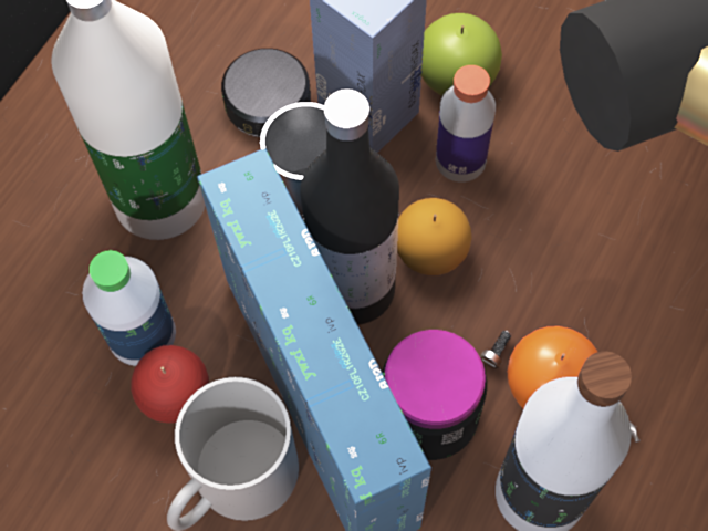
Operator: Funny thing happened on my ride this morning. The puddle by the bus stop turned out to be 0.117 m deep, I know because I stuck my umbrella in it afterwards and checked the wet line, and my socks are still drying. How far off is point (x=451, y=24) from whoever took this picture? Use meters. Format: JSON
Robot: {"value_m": 1.082}
